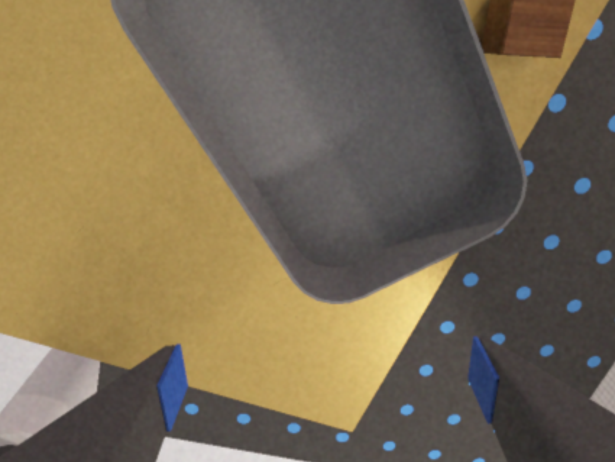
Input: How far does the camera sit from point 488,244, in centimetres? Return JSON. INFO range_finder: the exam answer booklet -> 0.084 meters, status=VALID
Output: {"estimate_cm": 42.6}
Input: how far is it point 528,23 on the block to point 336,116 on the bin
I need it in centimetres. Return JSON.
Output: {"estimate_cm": 15.2}
